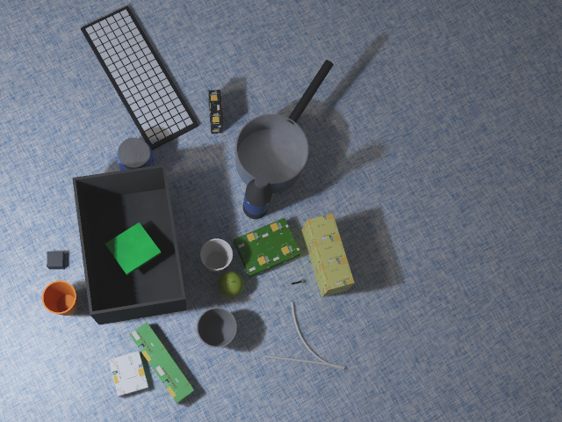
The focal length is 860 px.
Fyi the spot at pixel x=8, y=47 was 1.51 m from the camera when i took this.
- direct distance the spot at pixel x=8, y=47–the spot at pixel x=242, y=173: 0.48 m.
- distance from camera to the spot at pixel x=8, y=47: 1.51 m.
